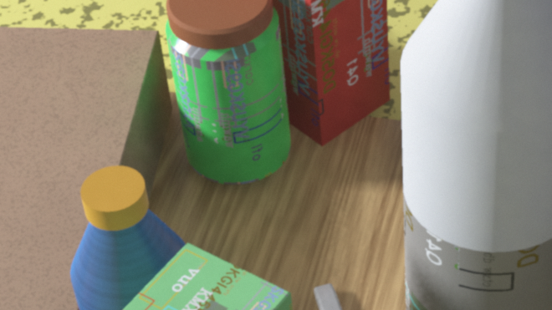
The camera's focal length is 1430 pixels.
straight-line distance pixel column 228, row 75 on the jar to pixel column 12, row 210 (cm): 14.7
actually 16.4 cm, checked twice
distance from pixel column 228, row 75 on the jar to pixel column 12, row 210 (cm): 16.4
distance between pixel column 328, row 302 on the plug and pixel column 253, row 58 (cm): 16.8
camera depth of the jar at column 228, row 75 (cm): 94.5
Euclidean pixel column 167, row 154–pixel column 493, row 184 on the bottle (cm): 40.2
